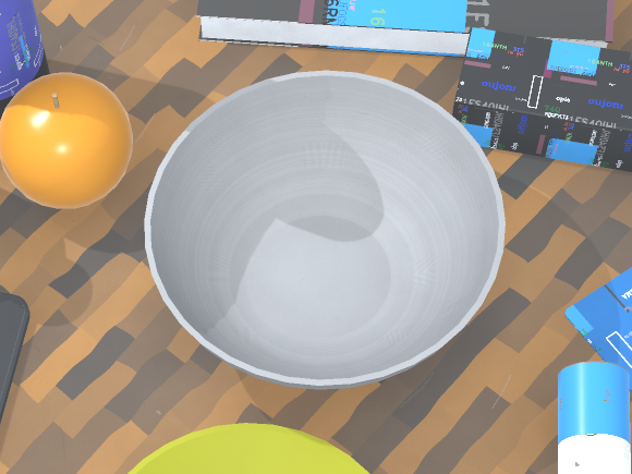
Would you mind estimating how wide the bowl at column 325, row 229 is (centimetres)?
~16.7 cm.
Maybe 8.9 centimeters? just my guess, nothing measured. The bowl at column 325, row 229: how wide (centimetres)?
~16.7 cm.
